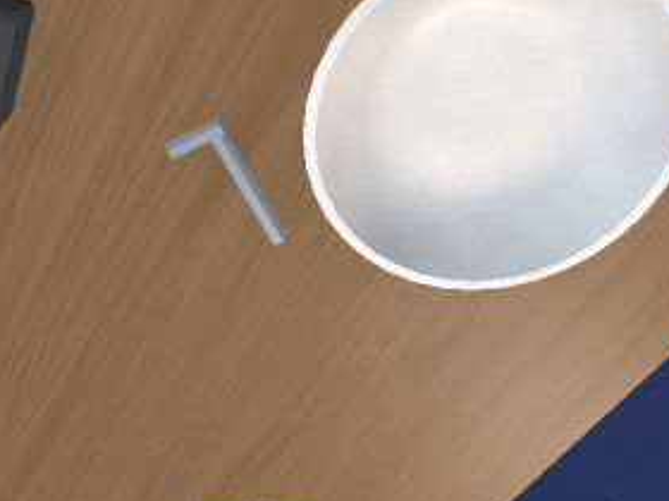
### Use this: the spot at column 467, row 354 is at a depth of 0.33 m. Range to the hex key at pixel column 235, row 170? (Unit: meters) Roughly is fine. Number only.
0.27

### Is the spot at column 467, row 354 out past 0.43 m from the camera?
No

